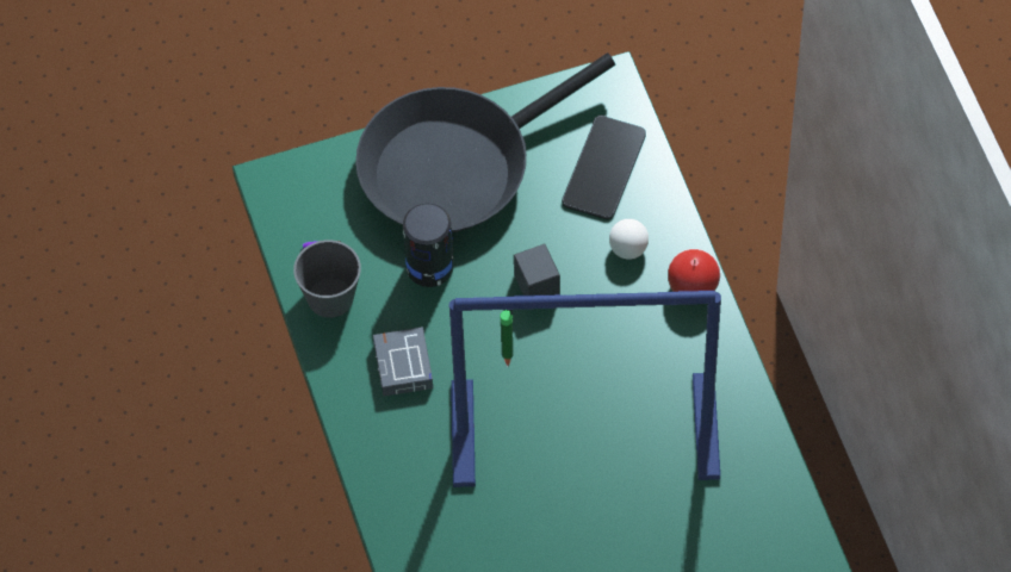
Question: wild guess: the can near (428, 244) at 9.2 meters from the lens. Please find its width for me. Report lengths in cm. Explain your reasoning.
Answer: Distance ≈ 480.2 cm
Edge pixels: (404, 246), (451, 244)
Size in the image = √((451 − 404)² + (246 − 244)²) = 47 px
Focal length ≈ 3520 px
Actual size = distance × size in the image ÷ focal length = 480.2 × 47 ÷ 3520 = 6.4 cm
